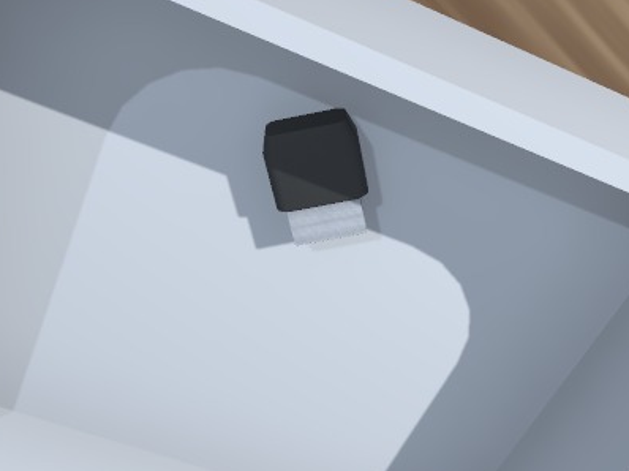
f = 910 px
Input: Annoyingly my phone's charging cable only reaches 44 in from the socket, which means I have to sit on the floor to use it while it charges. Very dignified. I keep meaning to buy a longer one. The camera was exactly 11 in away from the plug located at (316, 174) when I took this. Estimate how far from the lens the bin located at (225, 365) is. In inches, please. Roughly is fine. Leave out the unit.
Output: 13
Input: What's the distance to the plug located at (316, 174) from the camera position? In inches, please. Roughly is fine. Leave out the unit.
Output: 11
